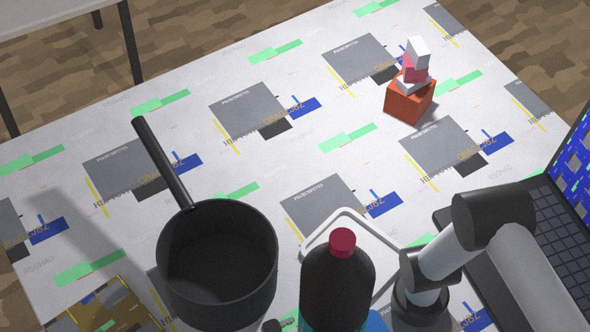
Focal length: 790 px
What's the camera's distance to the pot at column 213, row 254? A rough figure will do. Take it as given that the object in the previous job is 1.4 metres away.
~1.19 metres.
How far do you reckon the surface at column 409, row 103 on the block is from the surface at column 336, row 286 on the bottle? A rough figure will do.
~0.52 metres.
